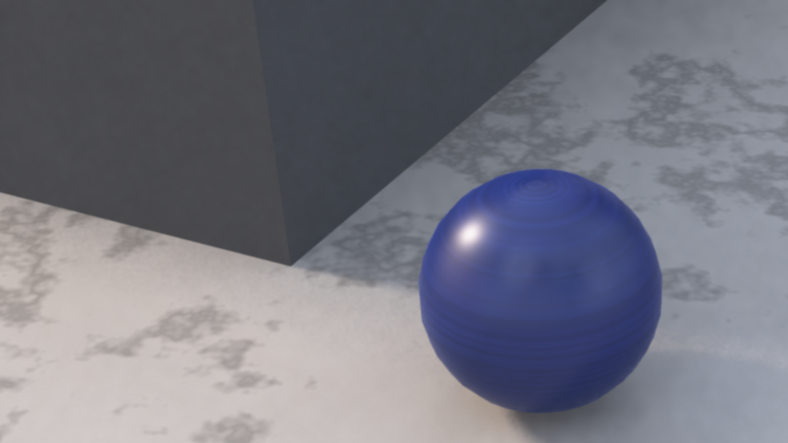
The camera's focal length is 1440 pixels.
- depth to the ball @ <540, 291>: 0.233 m
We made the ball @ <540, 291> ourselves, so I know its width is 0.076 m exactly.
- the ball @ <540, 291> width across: 0.076 m
